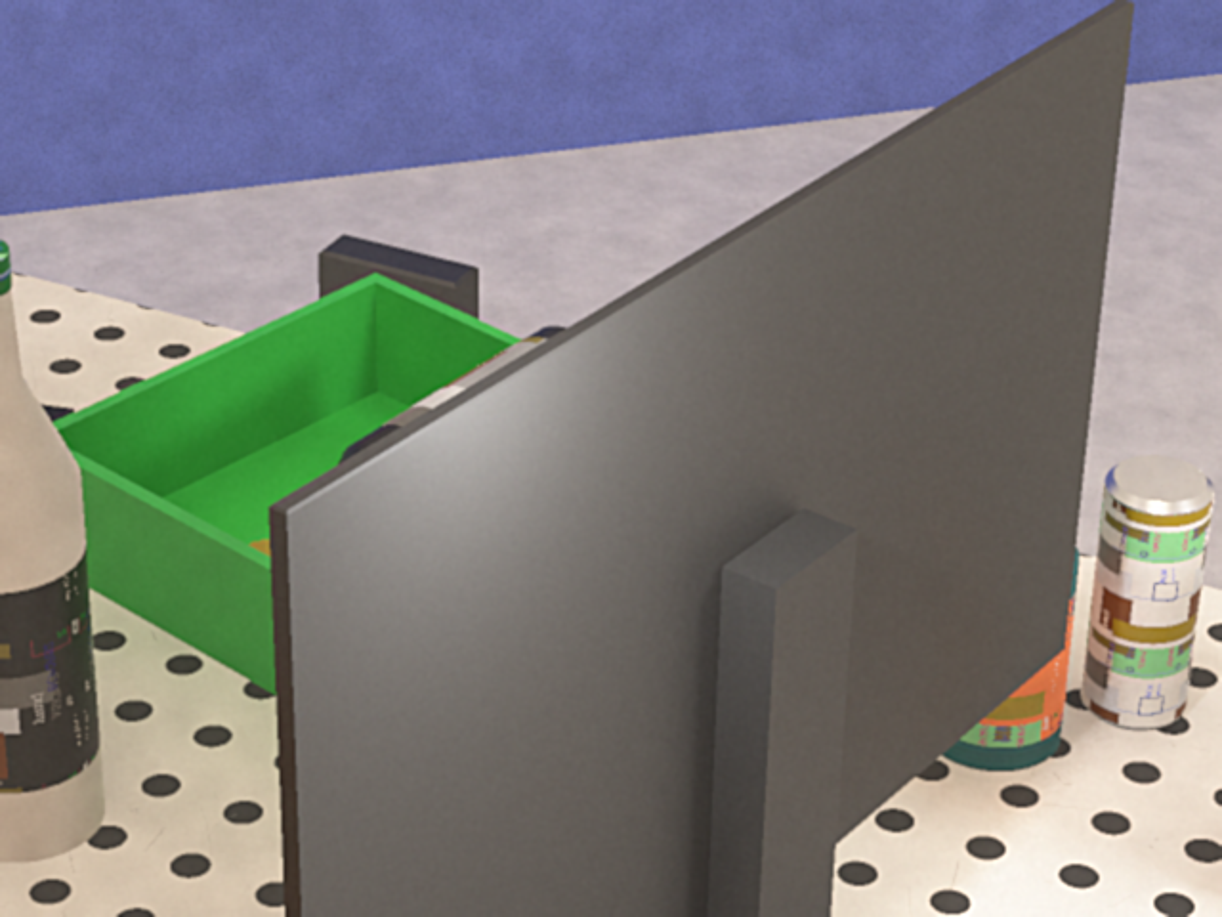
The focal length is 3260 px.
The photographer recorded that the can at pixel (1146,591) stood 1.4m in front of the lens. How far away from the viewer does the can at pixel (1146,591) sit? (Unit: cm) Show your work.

Depth = 140.0 cm (as stated)
No estimate is needed, so the answer is 140.0 cm.
